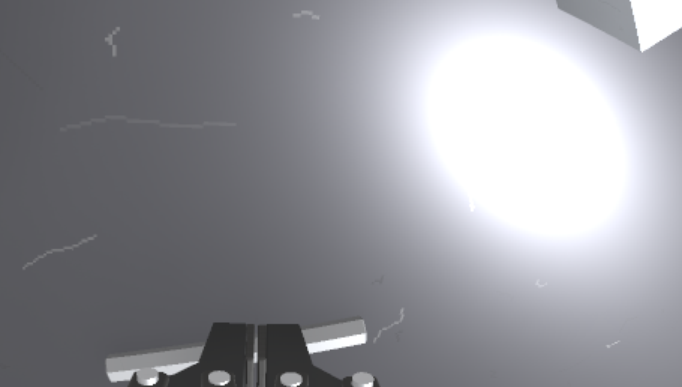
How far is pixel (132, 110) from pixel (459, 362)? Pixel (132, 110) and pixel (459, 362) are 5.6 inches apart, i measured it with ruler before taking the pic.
5.6 inches
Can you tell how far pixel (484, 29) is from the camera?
5.2 inches
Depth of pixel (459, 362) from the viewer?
7.8 inches
